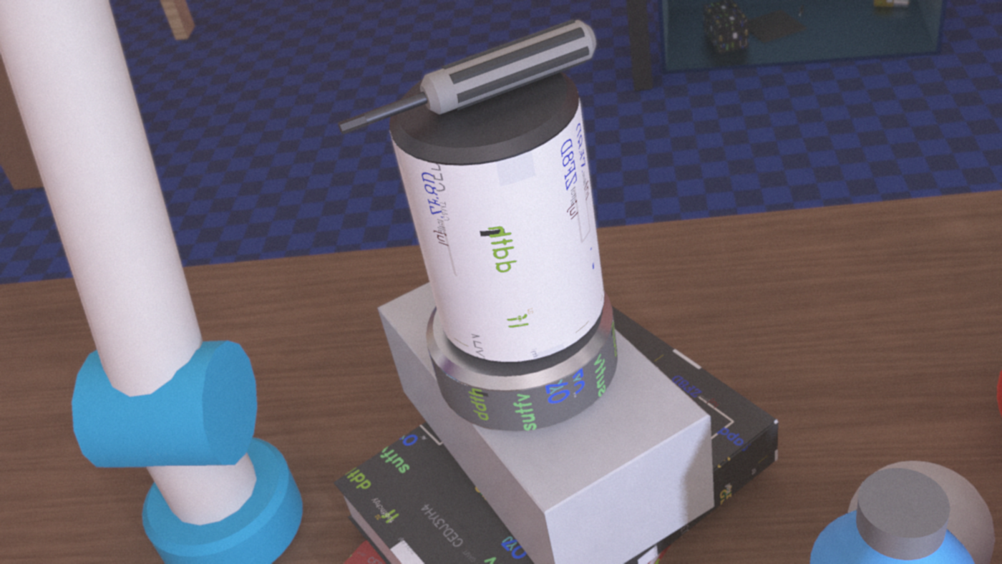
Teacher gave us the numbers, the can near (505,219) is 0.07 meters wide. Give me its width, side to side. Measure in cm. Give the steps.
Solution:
True size ≈ 7.0 cm (given)
There's nothing to calculate: the width is 7.0 cm.
